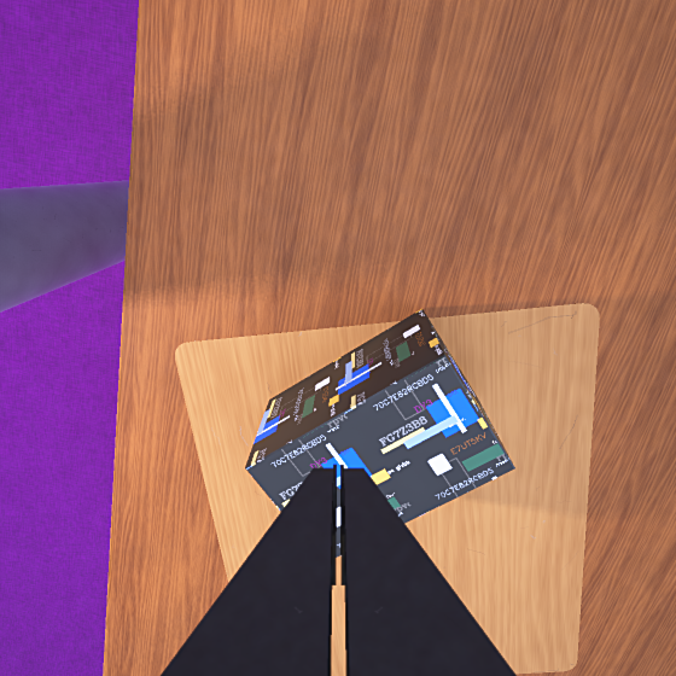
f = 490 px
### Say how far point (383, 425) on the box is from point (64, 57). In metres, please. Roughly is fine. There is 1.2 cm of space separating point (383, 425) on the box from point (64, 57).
Roughly 1.22m. The 1.2 cm figure must have the wrong number or unit.

